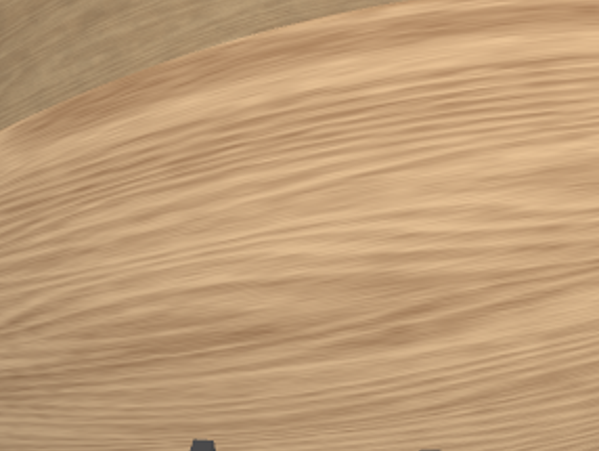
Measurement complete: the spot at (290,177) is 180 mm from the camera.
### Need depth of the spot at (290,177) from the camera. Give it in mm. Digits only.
180

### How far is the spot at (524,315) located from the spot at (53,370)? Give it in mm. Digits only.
237

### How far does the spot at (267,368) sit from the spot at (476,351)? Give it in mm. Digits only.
93

